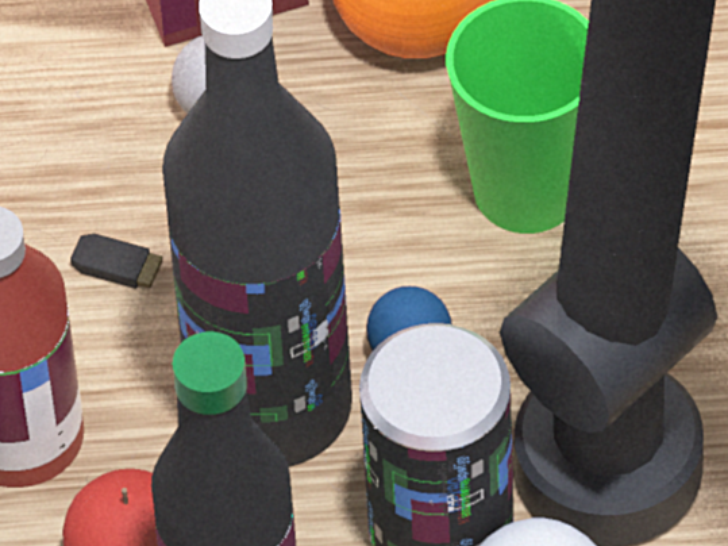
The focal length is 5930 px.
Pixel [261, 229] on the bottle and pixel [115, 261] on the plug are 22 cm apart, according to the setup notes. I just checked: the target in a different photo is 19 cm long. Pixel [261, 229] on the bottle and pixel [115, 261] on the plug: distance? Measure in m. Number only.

0.22

